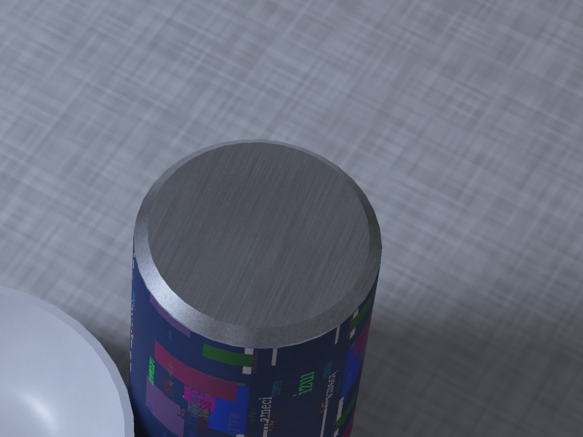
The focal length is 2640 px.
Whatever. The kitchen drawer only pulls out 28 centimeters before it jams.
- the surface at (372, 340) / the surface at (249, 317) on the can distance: 13 centimeters
